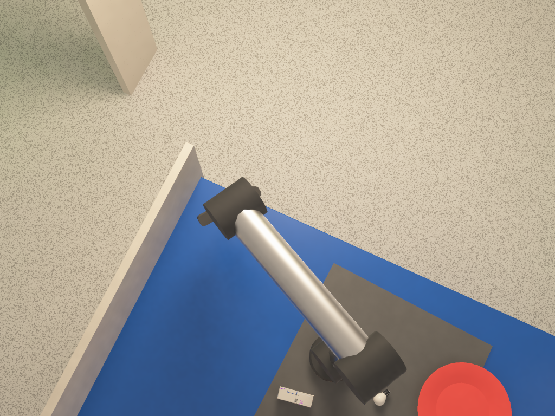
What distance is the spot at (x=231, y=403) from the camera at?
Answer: 5.3 feet
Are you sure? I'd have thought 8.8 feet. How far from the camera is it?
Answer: 5.3 feet
